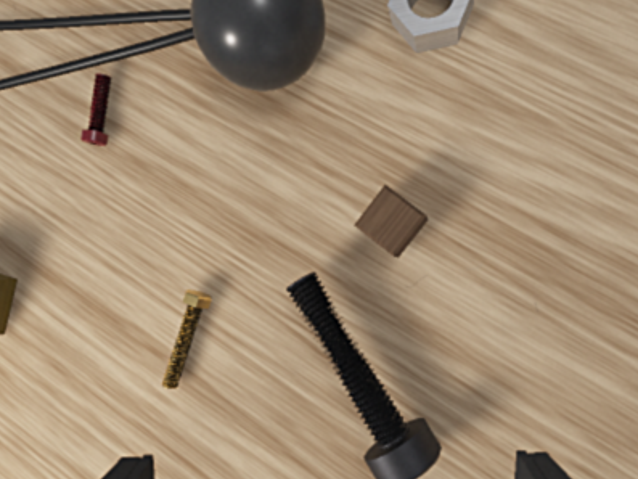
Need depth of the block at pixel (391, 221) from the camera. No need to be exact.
8 inches.
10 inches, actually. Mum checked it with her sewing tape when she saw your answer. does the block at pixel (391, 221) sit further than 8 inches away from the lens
Yes.
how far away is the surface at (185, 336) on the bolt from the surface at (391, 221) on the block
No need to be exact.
6 inches.
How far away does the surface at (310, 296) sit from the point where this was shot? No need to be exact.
11 inches.
